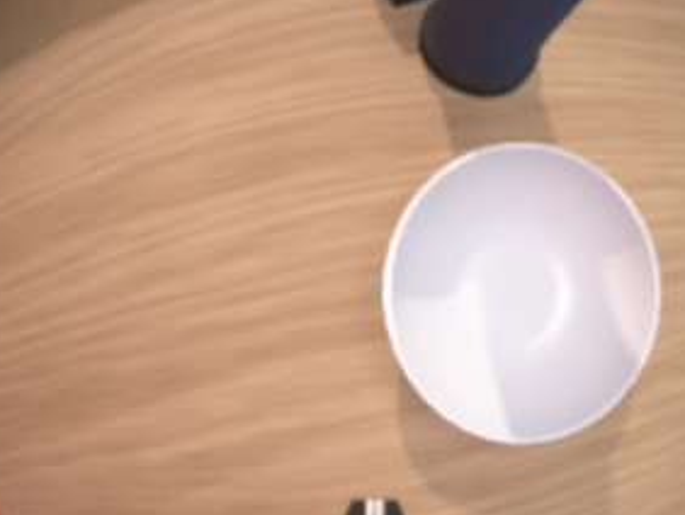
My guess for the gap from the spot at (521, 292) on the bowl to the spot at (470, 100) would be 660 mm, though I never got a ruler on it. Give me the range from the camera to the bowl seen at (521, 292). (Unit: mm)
278 mm
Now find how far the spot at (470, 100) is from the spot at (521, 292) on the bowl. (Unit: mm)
142 mm
